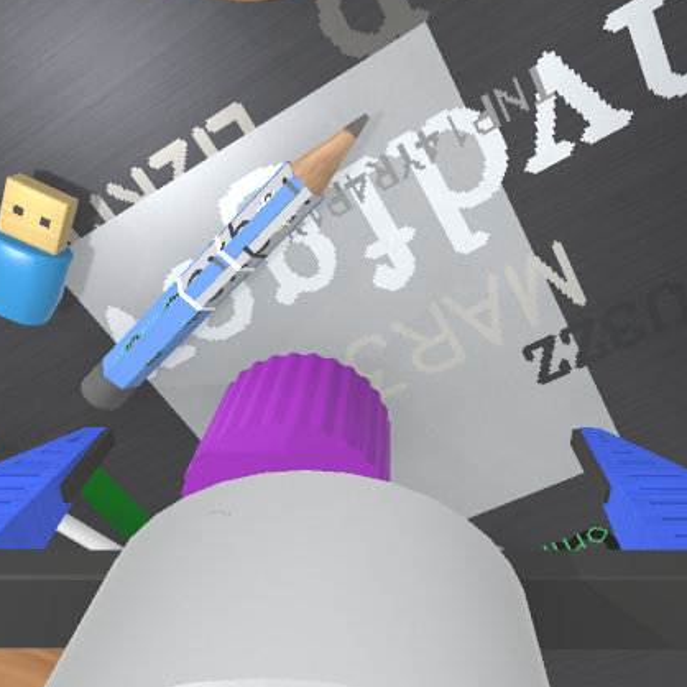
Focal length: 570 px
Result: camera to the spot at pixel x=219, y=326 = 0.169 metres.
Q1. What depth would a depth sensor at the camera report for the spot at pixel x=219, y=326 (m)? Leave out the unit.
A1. 0.169

